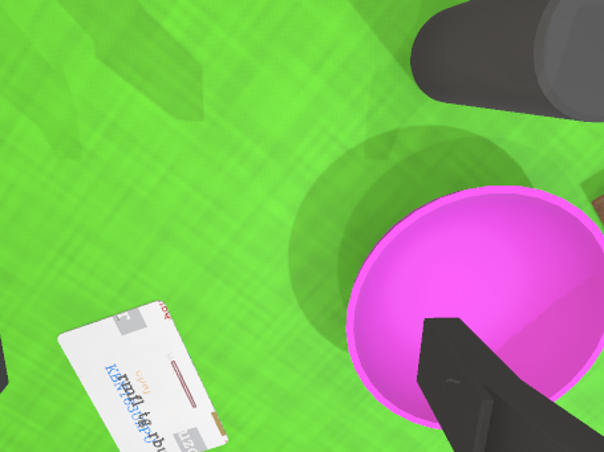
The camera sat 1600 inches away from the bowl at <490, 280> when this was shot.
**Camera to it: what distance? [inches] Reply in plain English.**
Roughly 8.9 inches. The 1600 inches figure must have the wrong number or unit.

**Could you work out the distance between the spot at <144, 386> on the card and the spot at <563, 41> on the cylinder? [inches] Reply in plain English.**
Estimated: 8.4 inches.

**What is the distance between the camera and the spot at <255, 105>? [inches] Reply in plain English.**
Roughly 7.7 inches.

